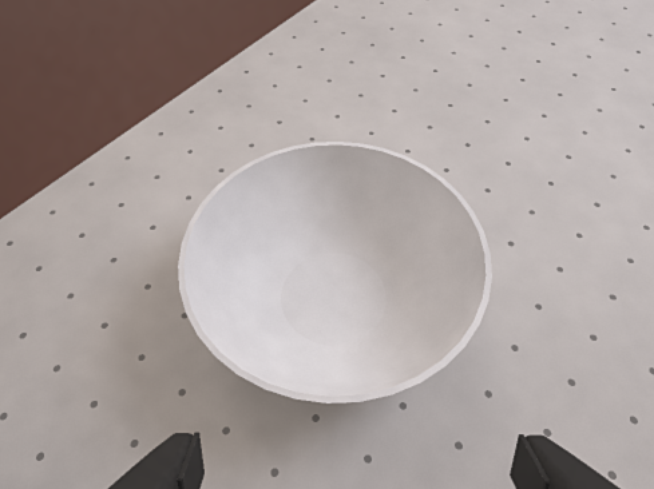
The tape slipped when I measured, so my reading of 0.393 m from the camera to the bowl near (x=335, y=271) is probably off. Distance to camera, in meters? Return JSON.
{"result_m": 0.286}

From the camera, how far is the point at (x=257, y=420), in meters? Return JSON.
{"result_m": 0.237}

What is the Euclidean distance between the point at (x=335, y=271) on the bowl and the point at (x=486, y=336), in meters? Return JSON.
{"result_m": 0.099}

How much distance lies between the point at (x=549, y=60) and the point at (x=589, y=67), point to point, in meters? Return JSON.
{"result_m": 0.035}

